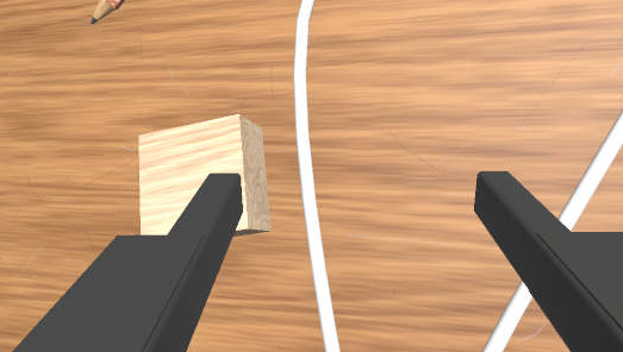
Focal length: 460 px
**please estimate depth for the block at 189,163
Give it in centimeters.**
Depth: 18.9 centimetres.

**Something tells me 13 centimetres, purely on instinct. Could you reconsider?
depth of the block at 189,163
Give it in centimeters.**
Its depth is about 18.9 centimetres.

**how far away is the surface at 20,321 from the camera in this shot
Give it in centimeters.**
It's roughly 23 centimetres from the lens.

